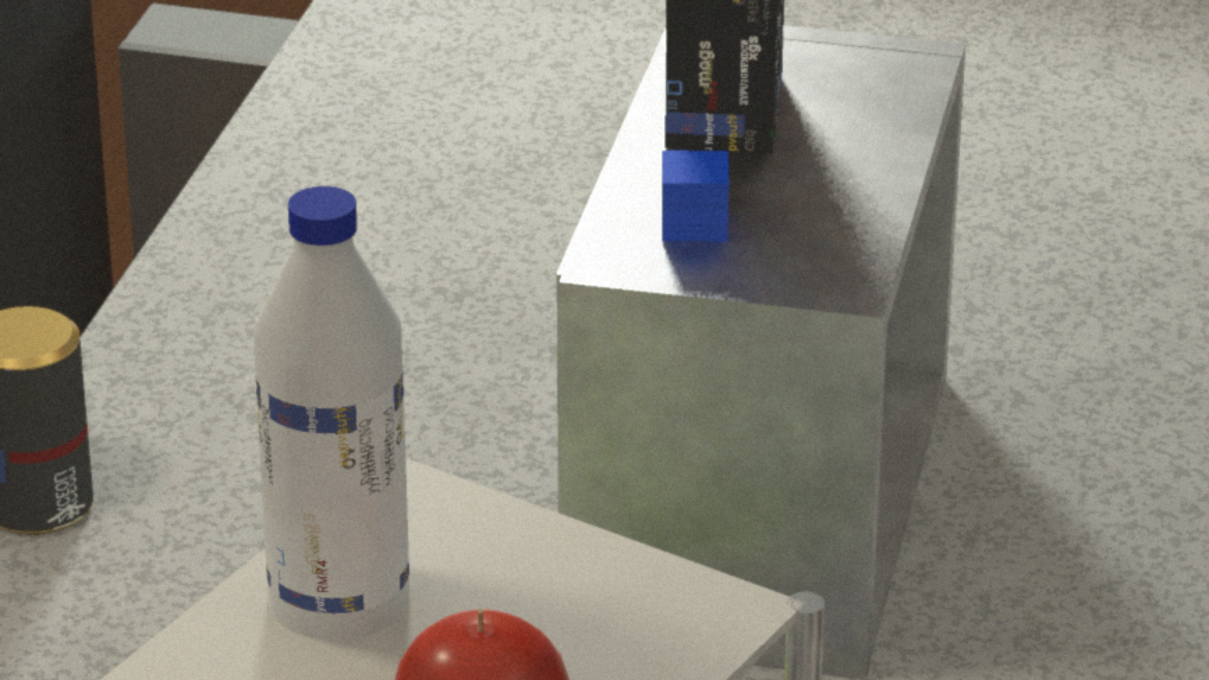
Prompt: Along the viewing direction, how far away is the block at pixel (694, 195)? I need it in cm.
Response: 213

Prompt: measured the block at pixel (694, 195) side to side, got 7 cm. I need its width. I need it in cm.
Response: 7

